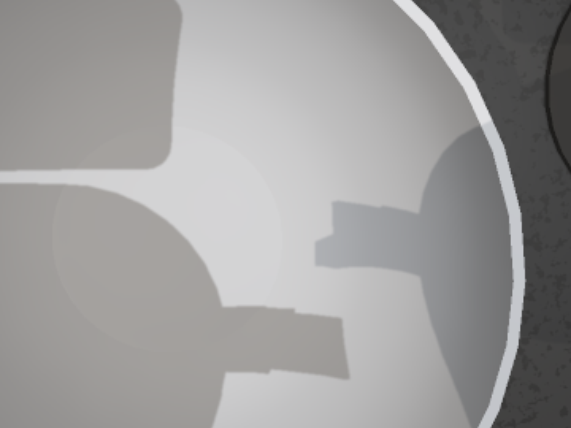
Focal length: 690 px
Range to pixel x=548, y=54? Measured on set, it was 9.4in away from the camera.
9.4in
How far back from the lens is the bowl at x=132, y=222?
around 9.4in
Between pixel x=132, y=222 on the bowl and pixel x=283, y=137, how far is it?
around 2.4in
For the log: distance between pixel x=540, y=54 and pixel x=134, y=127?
around 5.6in
